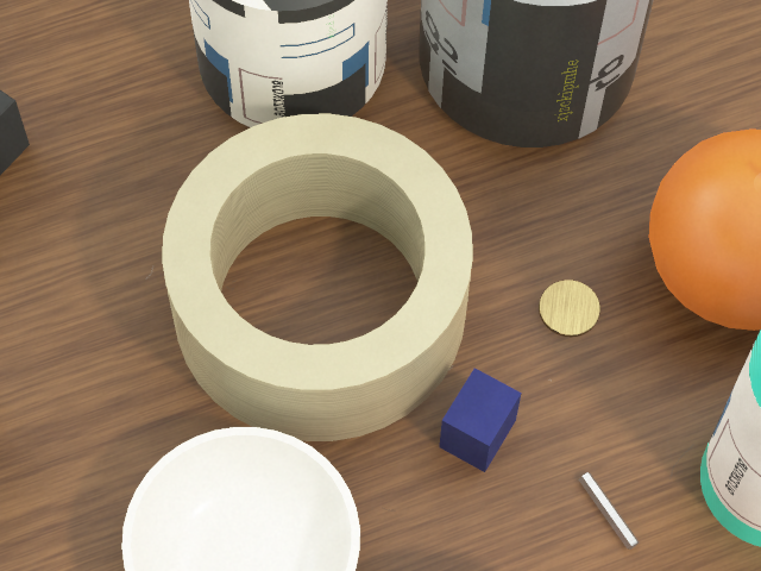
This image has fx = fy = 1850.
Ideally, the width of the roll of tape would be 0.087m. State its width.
0.106m

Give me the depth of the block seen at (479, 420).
0.647m

